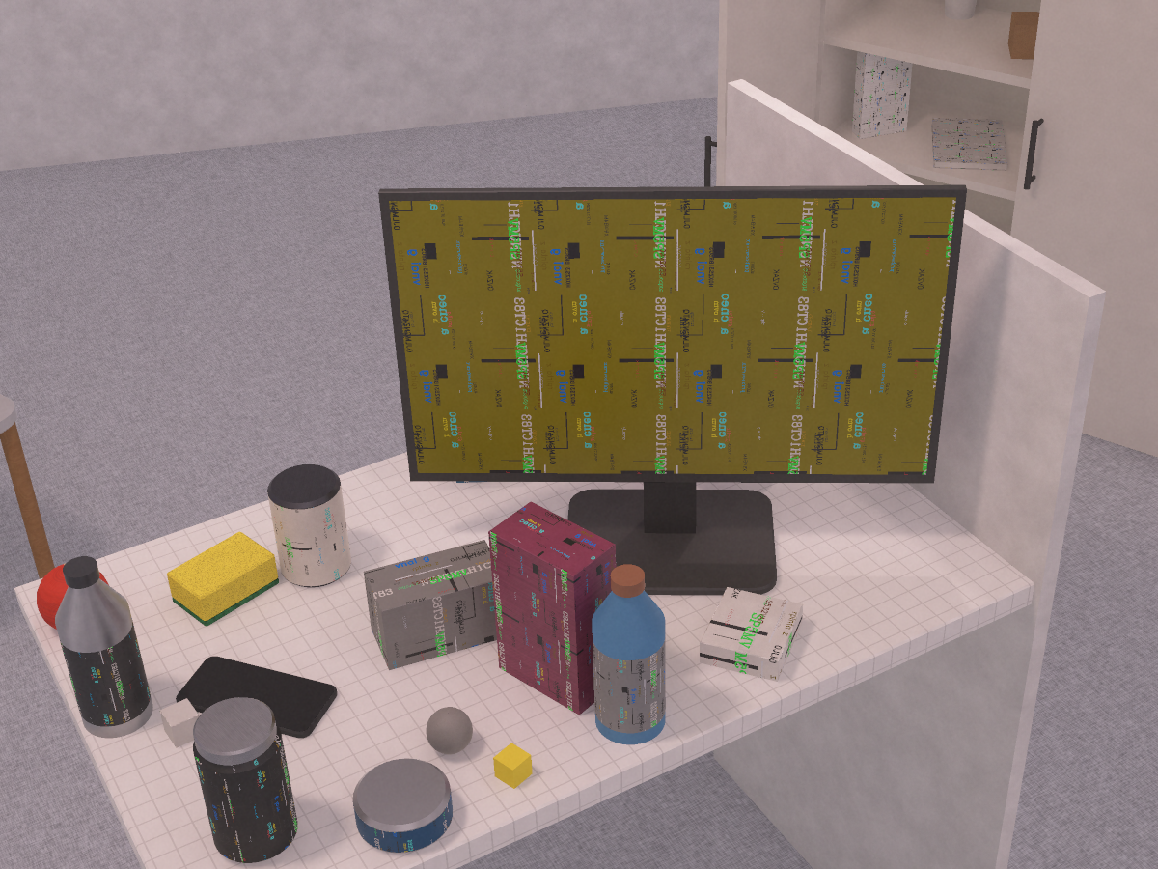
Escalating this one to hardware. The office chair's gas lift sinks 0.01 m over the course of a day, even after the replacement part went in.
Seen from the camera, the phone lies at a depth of 1.6 m.
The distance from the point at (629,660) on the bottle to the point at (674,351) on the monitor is 0.3 m.
